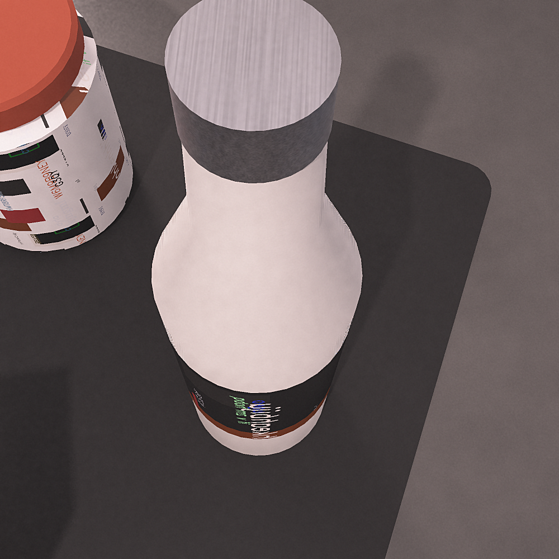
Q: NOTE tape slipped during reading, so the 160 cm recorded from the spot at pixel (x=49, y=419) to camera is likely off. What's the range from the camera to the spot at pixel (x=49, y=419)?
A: 33.3 cm
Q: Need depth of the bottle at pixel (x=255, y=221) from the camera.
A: 15.1 cm
